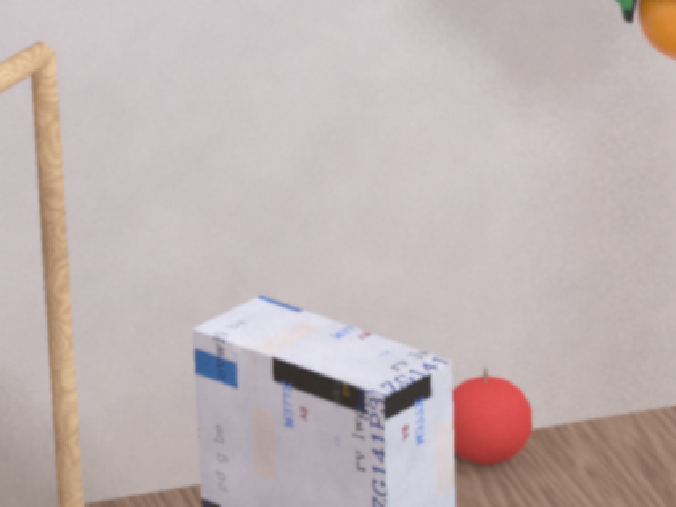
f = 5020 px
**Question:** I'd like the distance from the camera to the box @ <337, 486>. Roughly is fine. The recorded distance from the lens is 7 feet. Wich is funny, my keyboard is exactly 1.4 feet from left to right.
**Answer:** 7 feet

